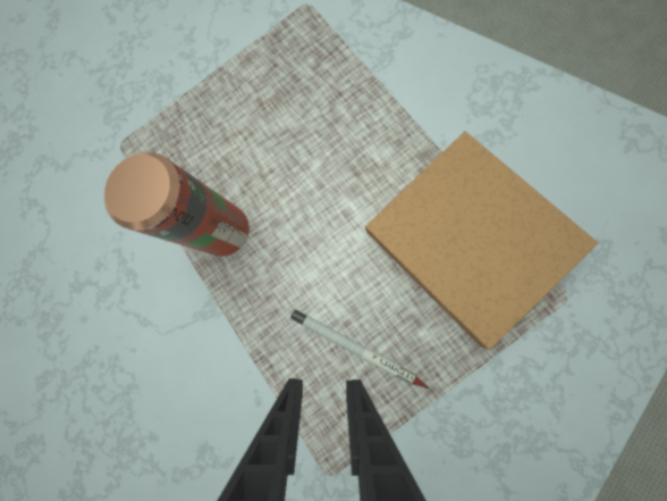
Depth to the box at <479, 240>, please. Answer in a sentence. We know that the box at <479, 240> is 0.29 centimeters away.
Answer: It looks closer to 29.9 centimeters, so I'd double-check that 0.29 centimeters.
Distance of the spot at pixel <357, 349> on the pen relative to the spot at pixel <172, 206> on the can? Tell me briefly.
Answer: approx 19 centimeters
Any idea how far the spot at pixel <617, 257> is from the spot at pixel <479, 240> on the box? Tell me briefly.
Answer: Straight line: 12.6 centimeters.
